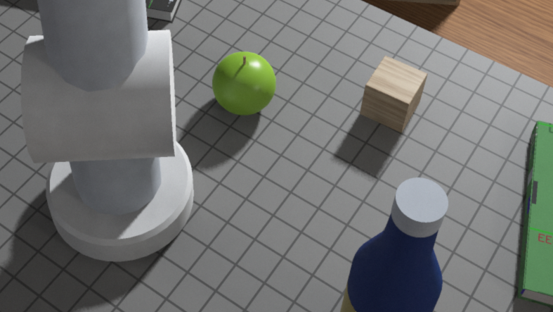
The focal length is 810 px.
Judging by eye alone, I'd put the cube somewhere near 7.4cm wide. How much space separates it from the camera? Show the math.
Physical size ≈ 5.3 cm
Opposite edges: (367, 81), (417, 104)
Apparent size = √((417 - 367)² + (104 - 81)²) = 55 px
Depth = focal length × physical size / apparent size = 810 × 5.3 / 55 = 78.1 cm
